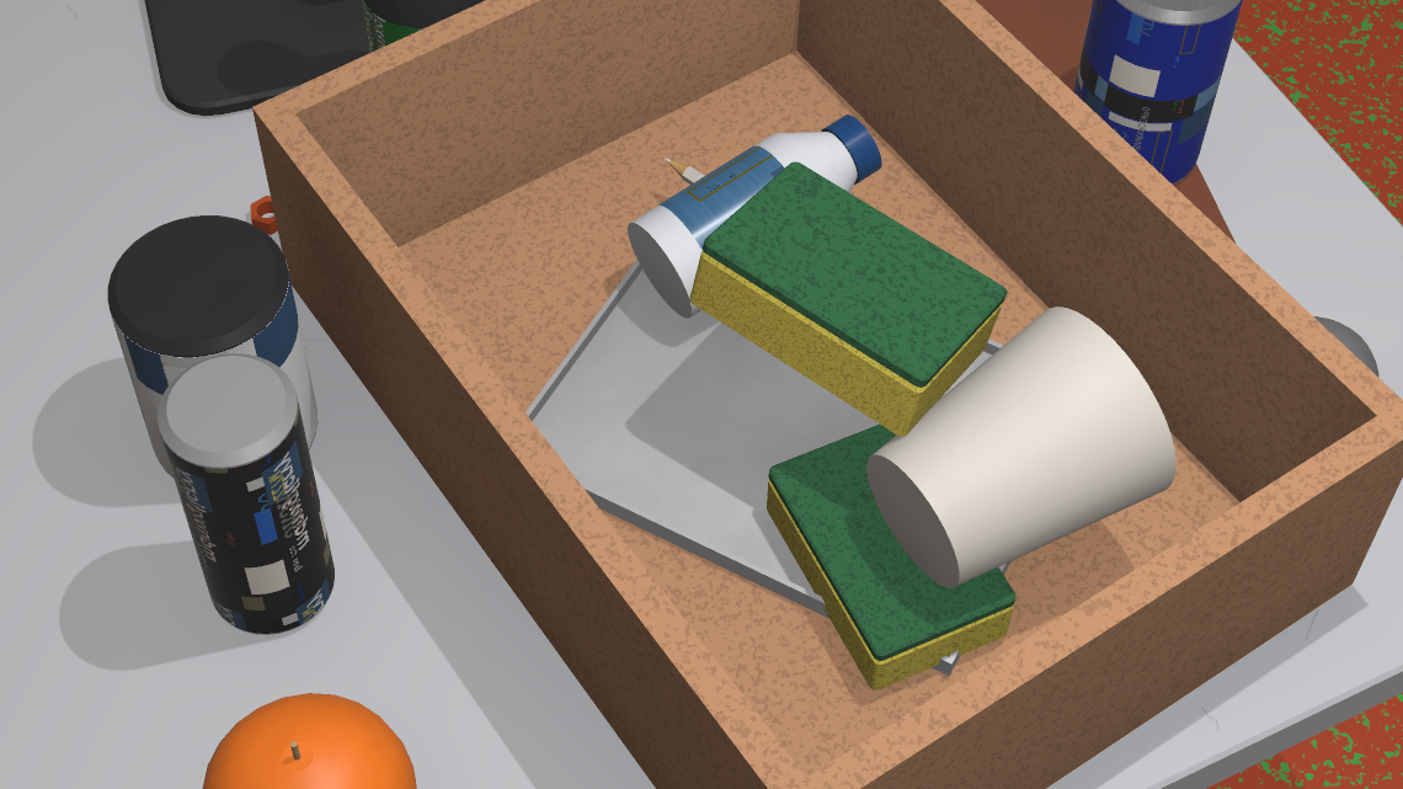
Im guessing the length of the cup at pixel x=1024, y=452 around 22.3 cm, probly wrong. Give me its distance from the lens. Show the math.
True size: about 11.8 cm
Edge pixels: (882, 511), (1144, 380)
Size in the image = sqrt((1144 - 882)^2 + (511 - 380)^2) = 293 px
Focal length: about 2250 px
Depth = focal length * true size / size in the image = 2250 * 11.8 / 293 = 90.6 cm
